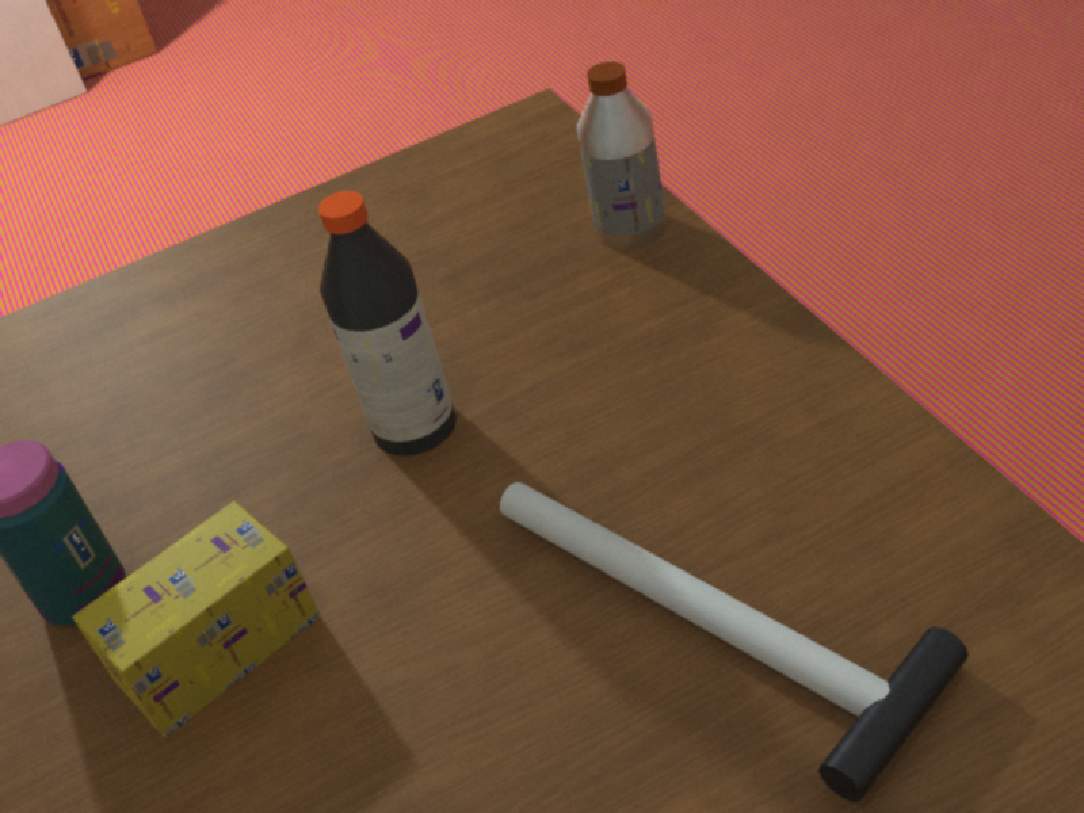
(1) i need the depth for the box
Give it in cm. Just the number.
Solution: 80.6
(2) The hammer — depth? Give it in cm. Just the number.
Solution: 77.4
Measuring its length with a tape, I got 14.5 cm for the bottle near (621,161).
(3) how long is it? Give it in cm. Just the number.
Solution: 14.5
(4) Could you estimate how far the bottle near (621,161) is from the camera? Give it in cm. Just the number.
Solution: 98.3
